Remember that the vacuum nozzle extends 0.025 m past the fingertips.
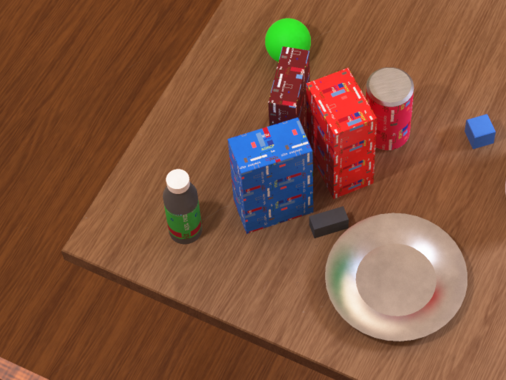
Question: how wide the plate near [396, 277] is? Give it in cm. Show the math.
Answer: Depth ≈ 201.7 cm
Opposite edges: (325, 277), (467, 277)
Apparent size = 467 − 325 = 142 px
Focal length ≈ 1500 px
True size = depth × apparent size ÷ focal length = 201.7 × 142 ÷ 1500 = 19.1 cm
